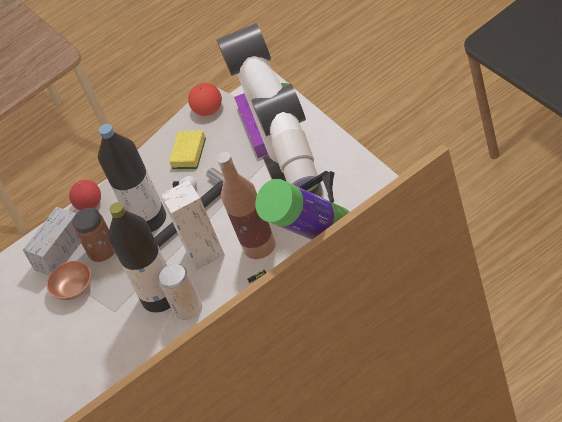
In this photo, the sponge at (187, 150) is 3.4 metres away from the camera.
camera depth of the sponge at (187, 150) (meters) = 3.4
